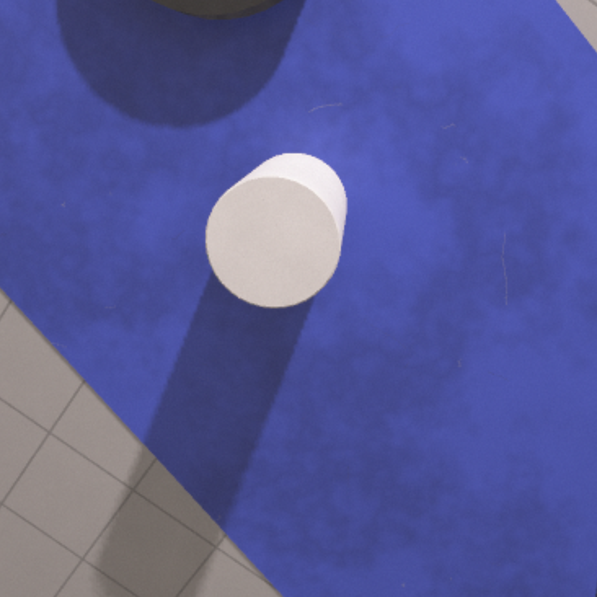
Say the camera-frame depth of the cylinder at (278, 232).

10.2 in

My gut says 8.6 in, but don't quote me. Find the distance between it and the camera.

10.2 in

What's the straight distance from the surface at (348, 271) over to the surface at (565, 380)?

4.6 in

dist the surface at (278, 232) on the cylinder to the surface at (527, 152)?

5.3 in

